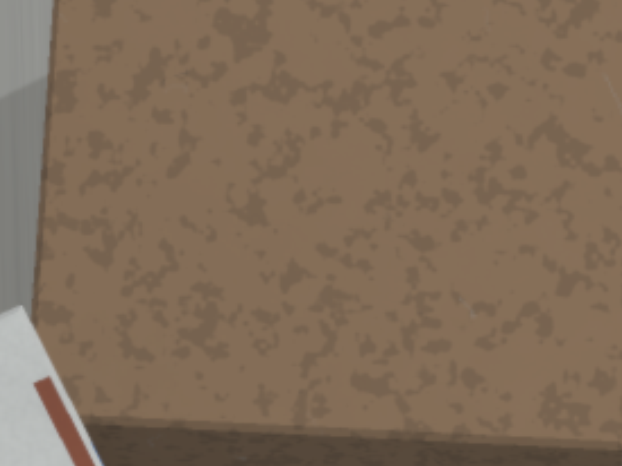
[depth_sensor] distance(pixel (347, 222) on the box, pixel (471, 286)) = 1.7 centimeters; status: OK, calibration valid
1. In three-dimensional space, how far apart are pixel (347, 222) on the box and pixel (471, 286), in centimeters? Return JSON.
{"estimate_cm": 1.7}
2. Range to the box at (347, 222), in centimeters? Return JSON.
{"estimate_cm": 70.5}
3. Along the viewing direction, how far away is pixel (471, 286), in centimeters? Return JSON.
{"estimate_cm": 70.2}
